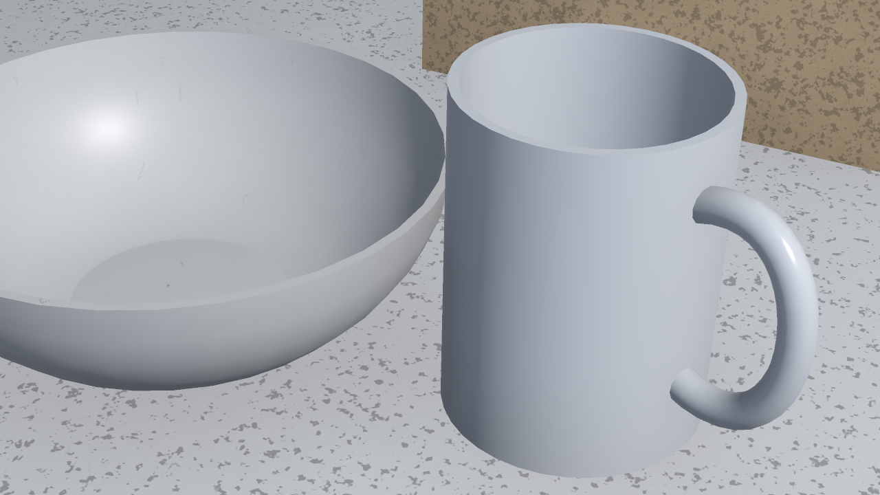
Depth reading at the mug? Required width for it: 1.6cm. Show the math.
Physical span ≈ 9.8 cm
Edge pixels: (443, 247), (805, 255)
Span in pixels = √((805 − 443)² + (255 − 247)²) = 362 px
Focal length ≈ 1480 px
Depth = focal length × physical span / span in pixels = 1480 × 9.8 / 362 = 40.1 cm
